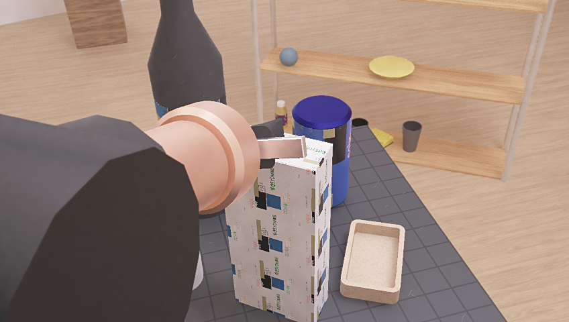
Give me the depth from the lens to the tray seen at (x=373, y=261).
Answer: About 596 millimeters
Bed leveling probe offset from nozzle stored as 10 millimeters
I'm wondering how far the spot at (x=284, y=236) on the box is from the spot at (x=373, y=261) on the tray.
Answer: About 158 millimeters
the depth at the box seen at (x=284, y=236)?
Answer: About 477 millimeters
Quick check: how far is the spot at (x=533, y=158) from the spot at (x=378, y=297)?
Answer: About 1680 millimeters
